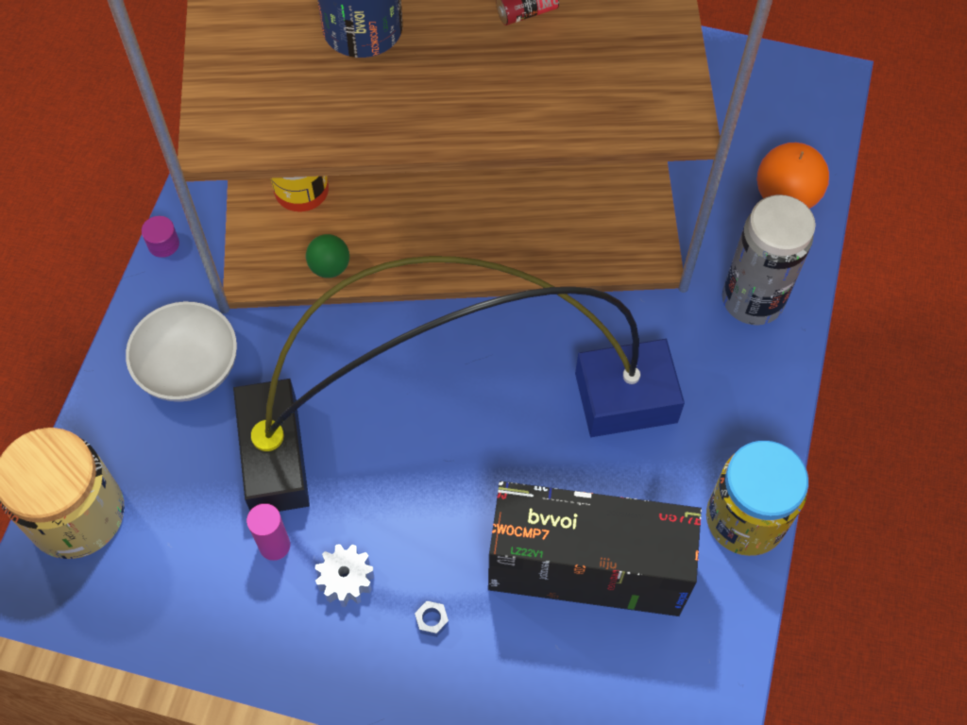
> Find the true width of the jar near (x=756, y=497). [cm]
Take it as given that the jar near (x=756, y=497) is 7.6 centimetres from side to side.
7.6 centimetres
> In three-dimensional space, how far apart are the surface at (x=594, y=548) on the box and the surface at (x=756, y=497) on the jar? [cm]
15.4 centimetres
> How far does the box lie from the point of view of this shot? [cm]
113.2 centimetres
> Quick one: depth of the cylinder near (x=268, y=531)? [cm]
117.5 centimetres
